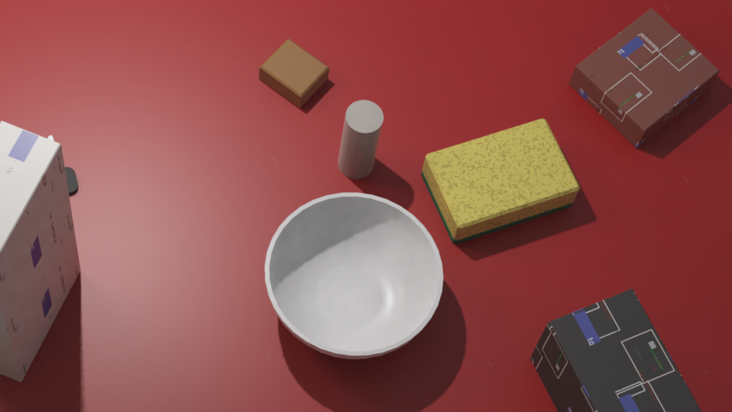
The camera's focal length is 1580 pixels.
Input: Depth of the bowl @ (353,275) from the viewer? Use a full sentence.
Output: The range from the camera to the bowl @ (353,275) is 112.4 centimeters.
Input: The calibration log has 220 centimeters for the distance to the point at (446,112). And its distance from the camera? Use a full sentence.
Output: The camera sees the point at (446,112) at a depth of 220 centimeters.
